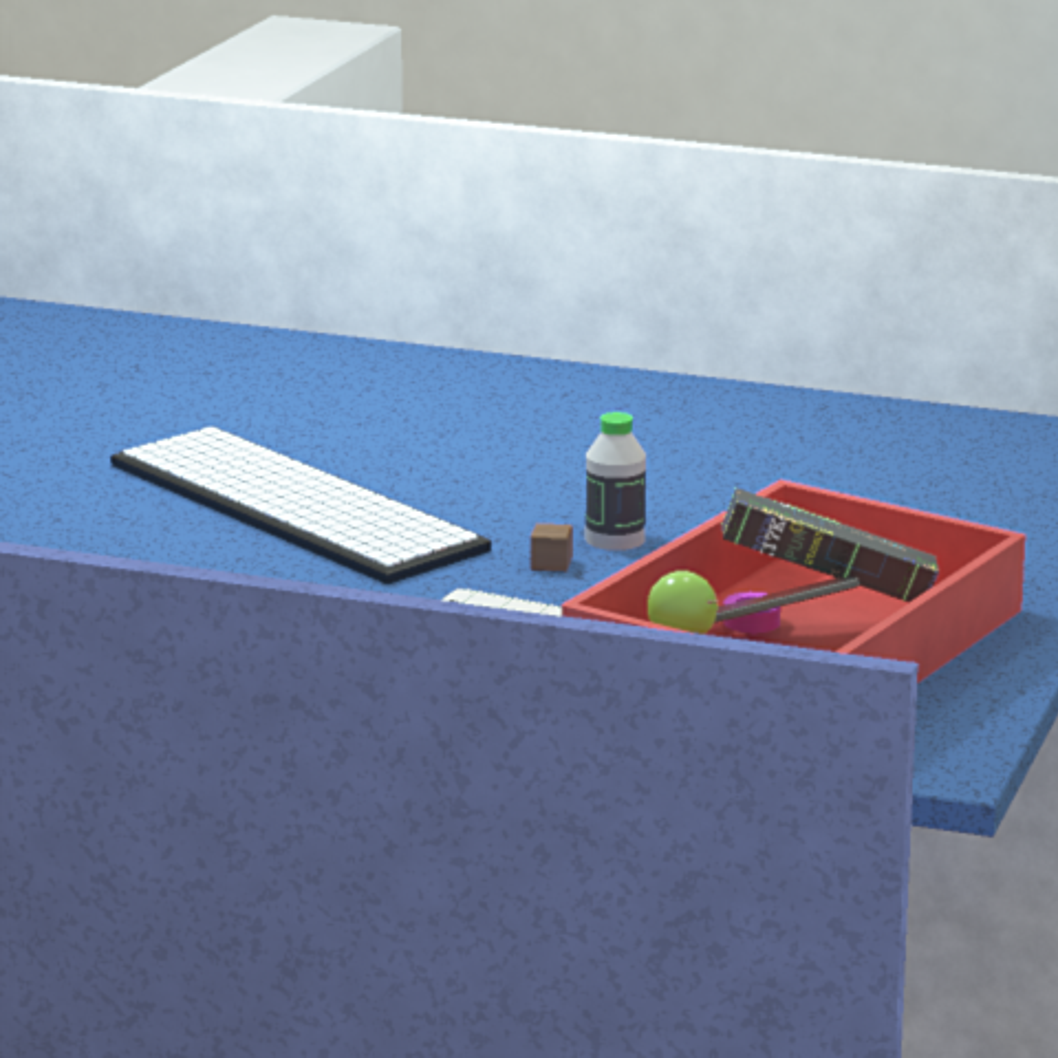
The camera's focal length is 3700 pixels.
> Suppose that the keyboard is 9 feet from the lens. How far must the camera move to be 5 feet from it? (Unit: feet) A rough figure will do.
4 feet.
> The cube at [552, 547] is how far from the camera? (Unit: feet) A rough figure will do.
Around 9 feet.
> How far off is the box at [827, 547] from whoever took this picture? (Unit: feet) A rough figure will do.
Around 8 feet.
